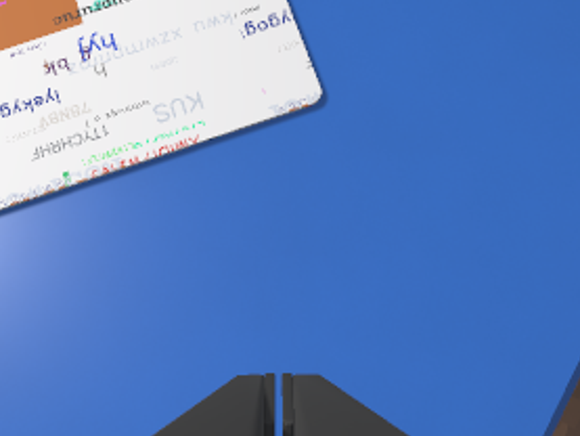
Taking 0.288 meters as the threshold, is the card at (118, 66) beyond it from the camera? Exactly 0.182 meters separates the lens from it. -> Nope.
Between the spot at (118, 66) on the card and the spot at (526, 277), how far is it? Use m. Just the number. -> 0.105
